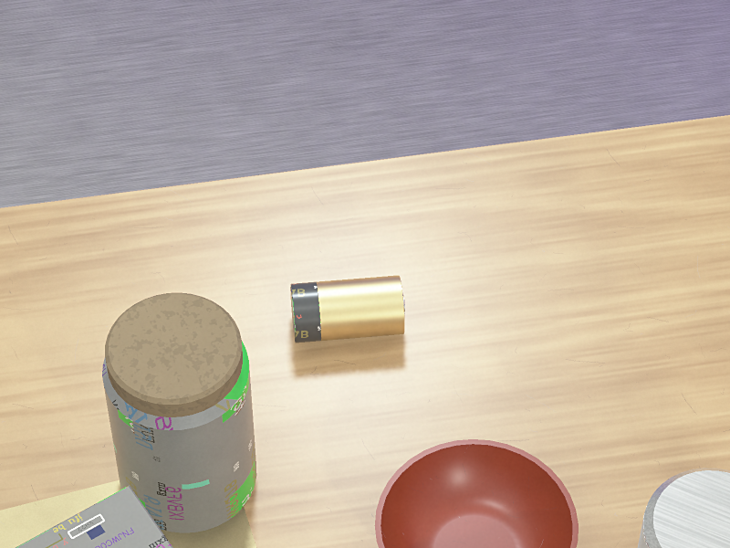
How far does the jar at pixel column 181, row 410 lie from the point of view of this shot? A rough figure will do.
106 cm
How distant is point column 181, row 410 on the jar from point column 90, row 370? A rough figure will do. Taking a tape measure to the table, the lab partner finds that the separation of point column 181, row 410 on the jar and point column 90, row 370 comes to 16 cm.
16 cm
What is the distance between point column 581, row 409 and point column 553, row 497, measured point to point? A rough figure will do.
7 cm
